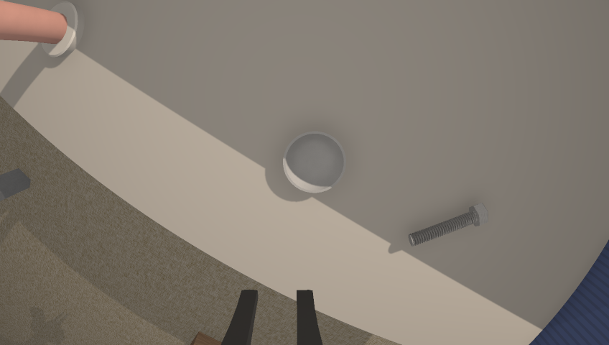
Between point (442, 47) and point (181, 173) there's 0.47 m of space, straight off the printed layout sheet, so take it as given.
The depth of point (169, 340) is 1.772 m.
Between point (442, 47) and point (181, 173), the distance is 0.47 m.
